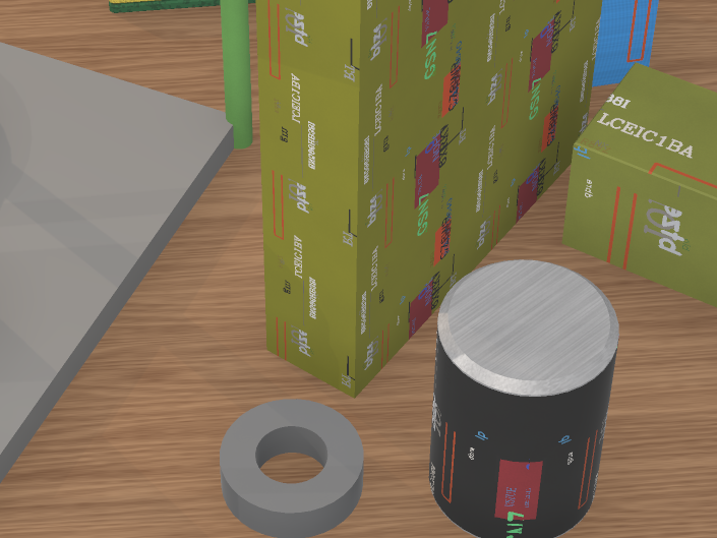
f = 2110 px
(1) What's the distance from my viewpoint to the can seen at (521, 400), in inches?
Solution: 33.3 in.
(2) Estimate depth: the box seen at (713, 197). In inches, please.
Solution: 38.3 in.
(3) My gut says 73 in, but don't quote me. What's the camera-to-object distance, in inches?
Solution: 38.3 in.
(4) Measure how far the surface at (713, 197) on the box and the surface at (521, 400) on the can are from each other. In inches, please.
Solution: 7.1 in.
